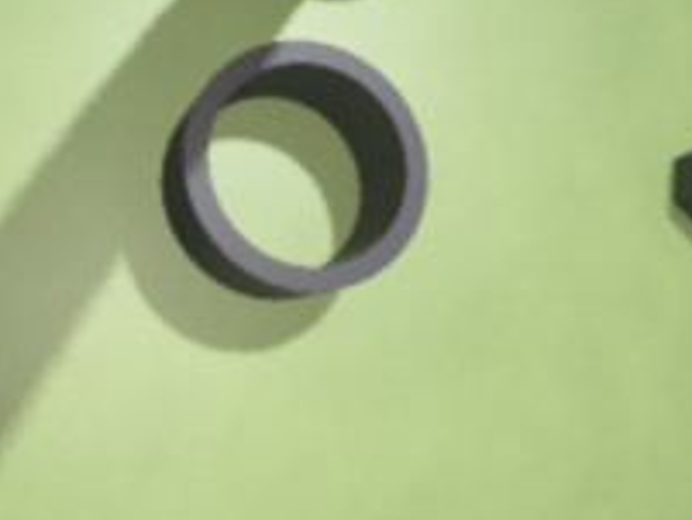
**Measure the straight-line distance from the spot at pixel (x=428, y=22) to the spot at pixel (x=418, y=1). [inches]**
About 0.4 inches.

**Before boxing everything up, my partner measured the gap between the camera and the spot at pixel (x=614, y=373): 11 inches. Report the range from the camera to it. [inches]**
11 inches.

